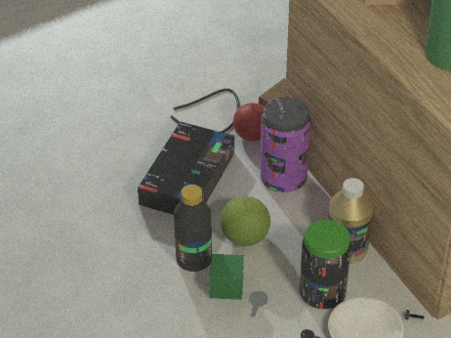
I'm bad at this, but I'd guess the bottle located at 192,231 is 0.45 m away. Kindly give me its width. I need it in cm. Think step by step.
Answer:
Distance ≈ 164.0 cm
Endpoints: (175, 228), (211, 228)
Size in pixels = 211 − 175 = 36 px
Focal length ≈ 1120 px
Real size = distance × size in pixels / focal length = 164.0 × 36 / 1120 = 5.3 cm
